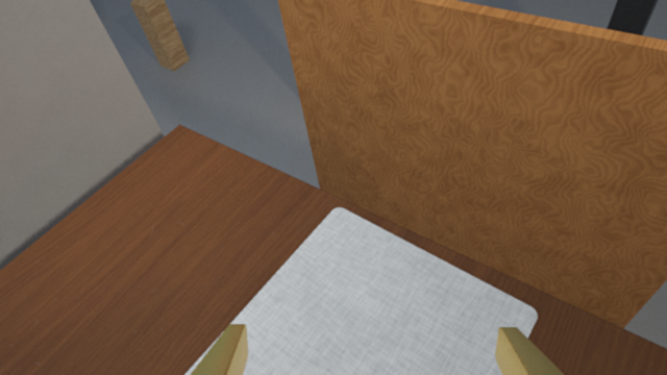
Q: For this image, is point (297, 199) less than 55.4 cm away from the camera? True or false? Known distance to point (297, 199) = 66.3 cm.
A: False
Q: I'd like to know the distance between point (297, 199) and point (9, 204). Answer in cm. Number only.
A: 48.6
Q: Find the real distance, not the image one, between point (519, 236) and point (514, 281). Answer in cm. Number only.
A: 49.6
